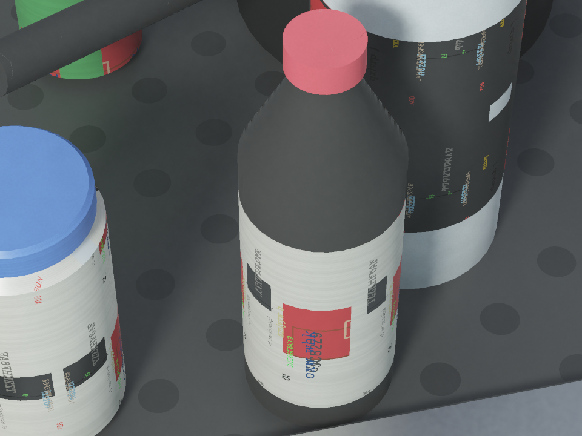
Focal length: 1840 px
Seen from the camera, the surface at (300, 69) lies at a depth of 64 cm.
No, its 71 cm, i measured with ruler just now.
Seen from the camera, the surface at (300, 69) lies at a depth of 71 cm.
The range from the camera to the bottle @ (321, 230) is 75 cm.
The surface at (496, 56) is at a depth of 81 cm.
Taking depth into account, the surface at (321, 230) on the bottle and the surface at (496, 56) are 12 cm apart.
